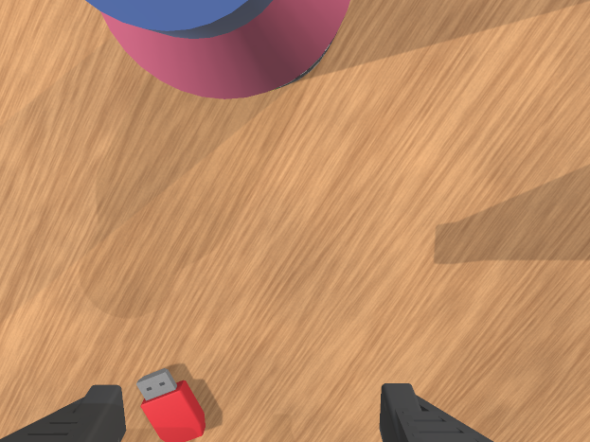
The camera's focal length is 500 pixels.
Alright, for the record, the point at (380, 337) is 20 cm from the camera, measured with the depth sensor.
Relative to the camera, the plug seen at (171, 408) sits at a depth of 20.3 cm.
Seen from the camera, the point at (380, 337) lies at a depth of 20 cm.
